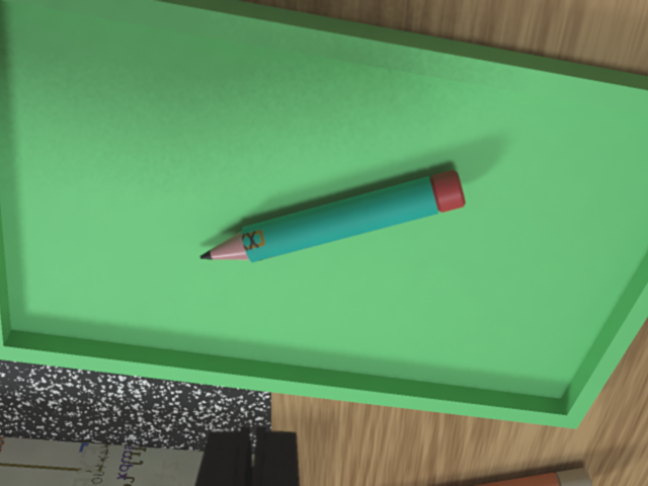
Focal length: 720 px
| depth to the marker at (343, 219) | 0.223 meters |
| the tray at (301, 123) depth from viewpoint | 0.215 meters |
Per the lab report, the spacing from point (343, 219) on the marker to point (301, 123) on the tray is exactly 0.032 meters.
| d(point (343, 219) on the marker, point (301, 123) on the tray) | 0.032 meters |
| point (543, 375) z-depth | 0.28 meters |
